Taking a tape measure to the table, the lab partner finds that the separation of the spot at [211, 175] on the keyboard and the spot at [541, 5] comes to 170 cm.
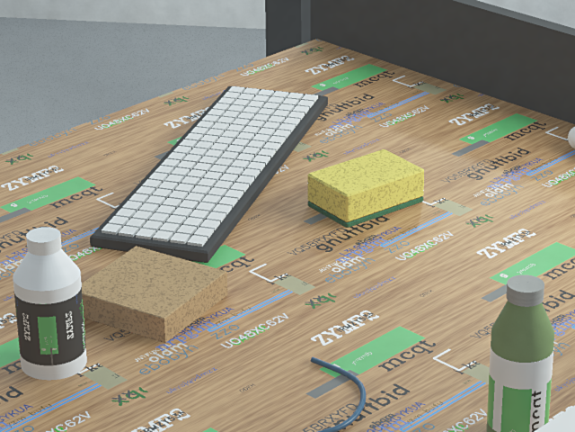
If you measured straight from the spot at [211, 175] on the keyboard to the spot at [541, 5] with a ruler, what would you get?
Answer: Straight line: 170 cm.
